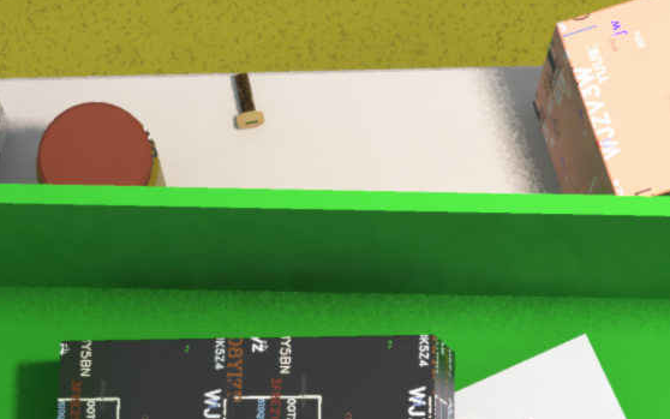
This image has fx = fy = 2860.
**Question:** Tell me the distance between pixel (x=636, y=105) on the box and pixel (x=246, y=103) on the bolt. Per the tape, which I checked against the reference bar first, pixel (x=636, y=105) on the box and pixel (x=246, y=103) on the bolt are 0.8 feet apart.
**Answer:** 0.8 feet

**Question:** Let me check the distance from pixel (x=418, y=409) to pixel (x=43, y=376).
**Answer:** approx. 0.7 feet

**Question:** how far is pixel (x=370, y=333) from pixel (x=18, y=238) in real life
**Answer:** approx. 0.7 feet

